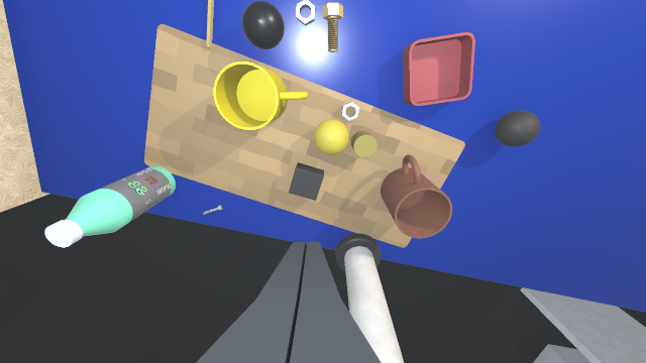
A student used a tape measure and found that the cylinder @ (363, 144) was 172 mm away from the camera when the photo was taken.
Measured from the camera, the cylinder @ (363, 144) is 172 mm away.
